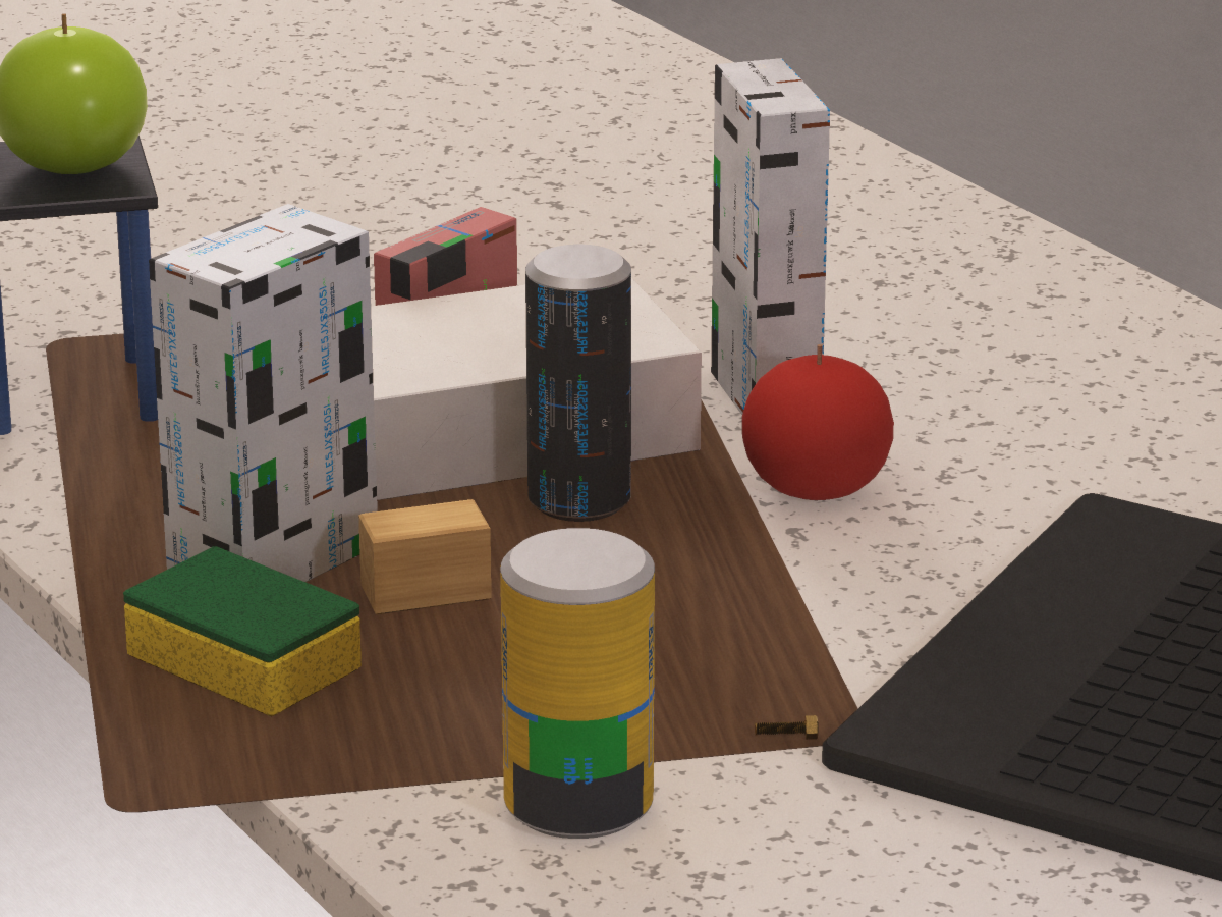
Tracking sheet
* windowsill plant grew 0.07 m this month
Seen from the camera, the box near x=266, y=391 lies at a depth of 1.76 m.
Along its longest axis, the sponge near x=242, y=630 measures 0.11 m.
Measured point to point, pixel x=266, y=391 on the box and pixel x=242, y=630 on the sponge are 0.12 m apart.
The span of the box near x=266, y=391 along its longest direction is 0.17 m.
